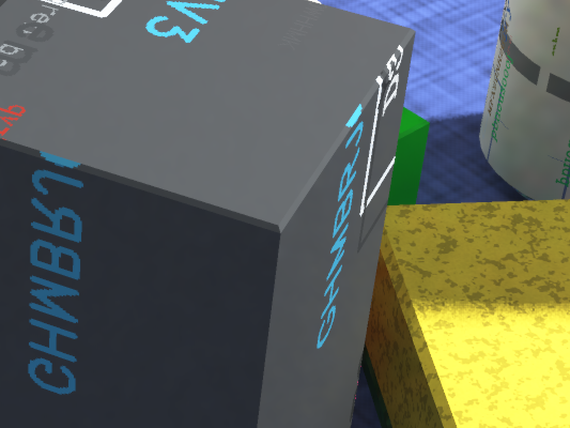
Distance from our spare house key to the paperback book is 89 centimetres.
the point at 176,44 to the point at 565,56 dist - 17 centimetres
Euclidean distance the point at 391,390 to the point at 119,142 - 14 centimetres
